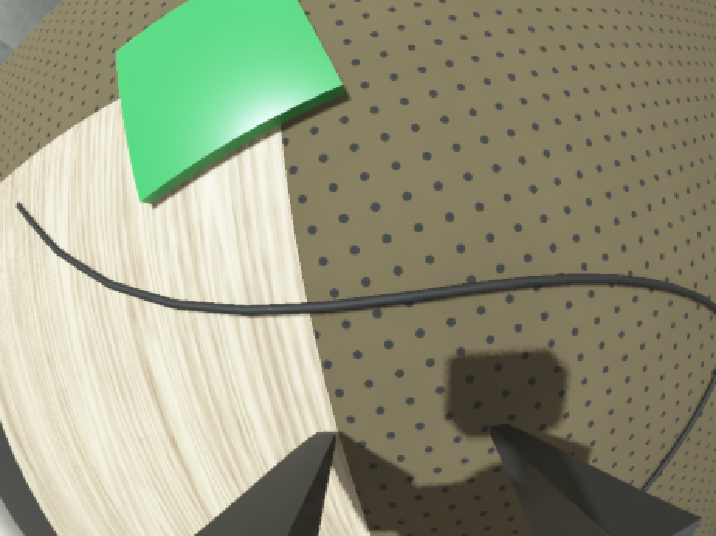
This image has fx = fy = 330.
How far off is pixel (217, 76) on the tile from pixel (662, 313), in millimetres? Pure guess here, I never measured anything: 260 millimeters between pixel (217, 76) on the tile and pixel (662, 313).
226
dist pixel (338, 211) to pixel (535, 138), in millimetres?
84
